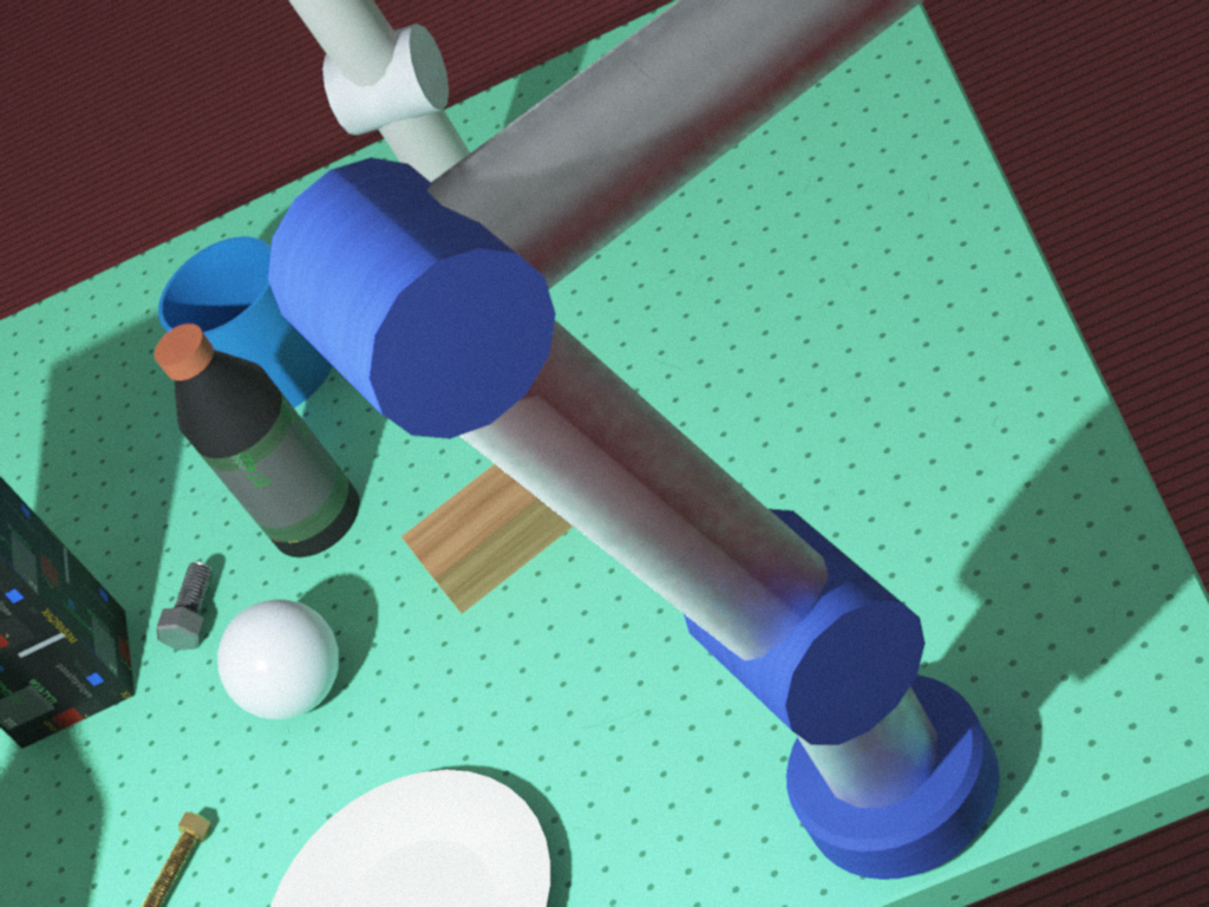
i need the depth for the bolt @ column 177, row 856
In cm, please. ~137 cm
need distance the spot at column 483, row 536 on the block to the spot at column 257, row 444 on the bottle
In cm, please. ~14 cm
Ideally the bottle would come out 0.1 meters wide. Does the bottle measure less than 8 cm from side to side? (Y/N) Y
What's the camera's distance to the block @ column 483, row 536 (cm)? ~139 cm
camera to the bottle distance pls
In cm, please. ~142 cm
